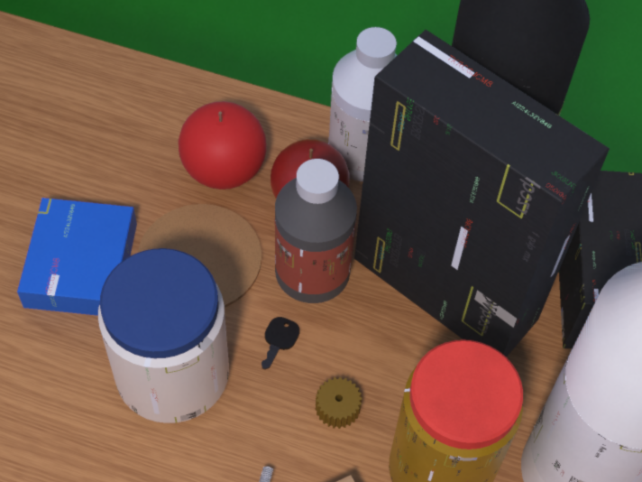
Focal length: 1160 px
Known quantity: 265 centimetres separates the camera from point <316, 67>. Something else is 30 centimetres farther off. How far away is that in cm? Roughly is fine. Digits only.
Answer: 295
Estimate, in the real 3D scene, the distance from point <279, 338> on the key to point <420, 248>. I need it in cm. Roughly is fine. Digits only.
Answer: 17
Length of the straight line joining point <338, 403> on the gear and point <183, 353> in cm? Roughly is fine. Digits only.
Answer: 17
